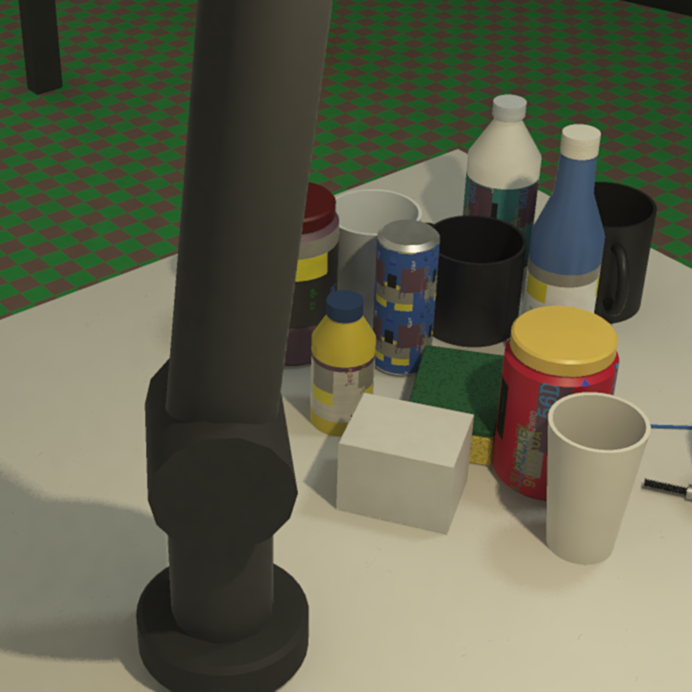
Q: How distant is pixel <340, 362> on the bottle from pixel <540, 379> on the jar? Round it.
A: 17 cm
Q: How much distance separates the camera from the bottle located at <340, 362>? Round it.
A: 117 cm
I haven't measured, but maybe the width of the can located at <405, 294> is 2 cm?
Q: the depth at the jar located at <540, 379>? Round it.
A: 107 cm
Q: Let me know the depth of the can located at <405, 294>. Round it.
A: 123 cm
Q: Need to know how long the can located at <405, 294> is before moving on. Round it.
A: 14 cm
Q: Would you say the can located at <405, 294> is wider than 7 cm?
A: no
